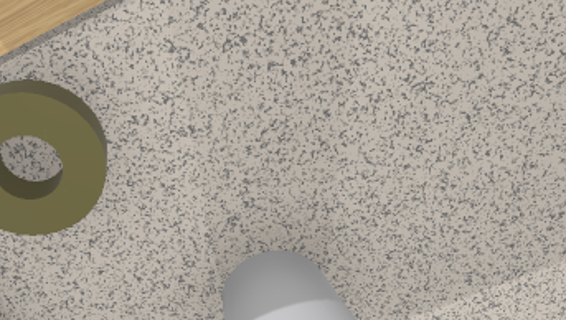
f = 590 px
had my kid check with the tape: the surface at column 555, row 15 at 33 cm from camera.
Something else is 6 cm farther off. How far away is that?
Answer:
39 cm
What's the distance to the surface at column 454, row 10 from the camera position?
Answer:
about 31.6 cm
